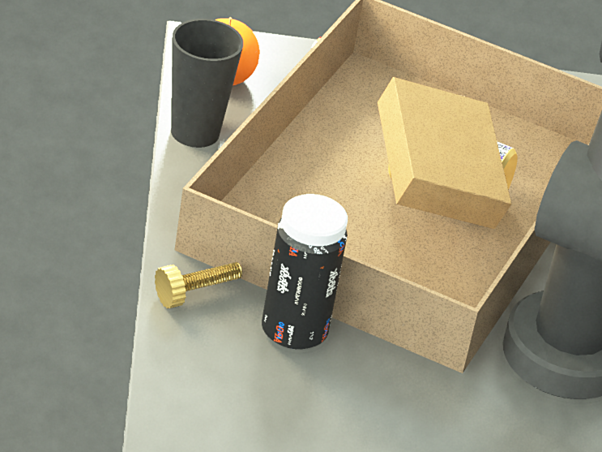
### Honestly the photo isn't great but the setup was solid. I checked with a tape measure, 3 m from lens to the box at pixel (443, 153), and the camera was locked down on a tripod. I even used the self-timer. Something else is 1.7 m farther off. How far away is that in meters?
Going by the figure you gave, it's 4.7 m.

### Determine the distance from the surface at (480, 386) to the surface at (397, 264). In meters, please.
I get 0.23 m.

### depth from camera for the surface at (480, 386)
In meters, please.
It's 2.88 m away.

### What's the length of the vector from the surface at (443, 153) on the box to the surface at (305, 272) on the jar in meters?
0.3 m

